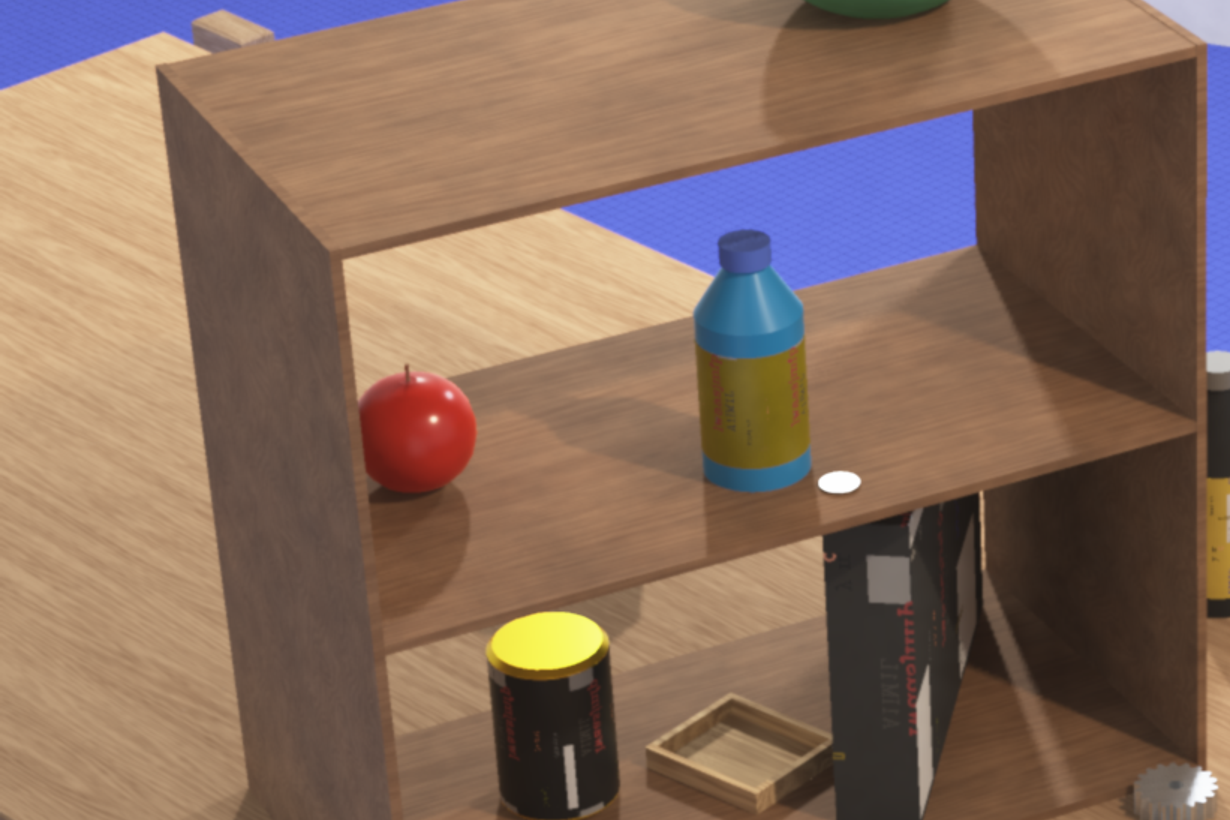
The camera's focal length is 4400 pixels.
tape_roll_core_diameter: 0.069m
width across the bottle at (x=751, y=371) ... 0.06m
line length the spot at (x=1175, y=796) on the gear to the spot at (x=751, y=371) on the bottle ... 0.39m
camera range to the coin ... 2.53m
